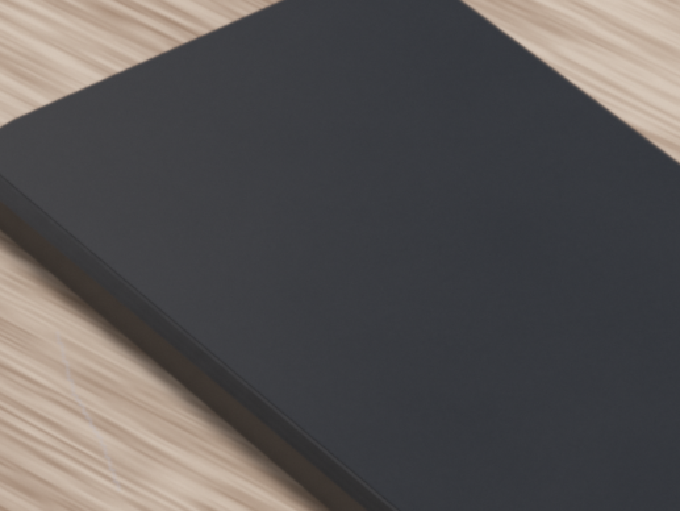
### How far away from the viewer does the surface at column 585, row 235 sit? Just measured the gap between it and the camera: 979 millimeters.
979 millimeters

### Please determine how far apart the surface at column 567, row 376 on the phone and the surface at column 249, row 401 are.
54 millimeters

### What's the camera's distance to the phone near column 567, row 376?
949 millimeters

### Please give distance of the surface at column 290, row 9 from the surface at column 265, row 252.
72 millimeters

